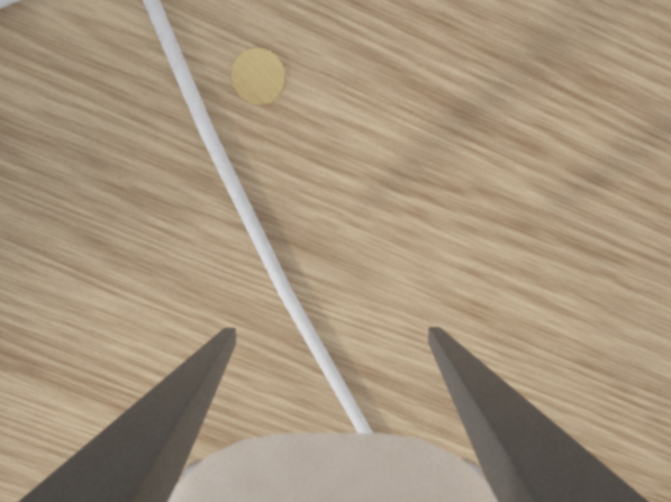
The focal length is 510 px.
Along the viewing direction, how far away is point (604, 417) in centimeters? 22.2 cm.
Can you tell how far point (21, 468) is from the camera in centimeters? 22.8 cm.
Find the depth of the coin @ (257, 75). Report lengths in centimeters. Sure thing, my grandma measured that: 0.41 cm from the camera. Roughly 19 cm. The 0.41 cm figure must have the wrong number or unit.
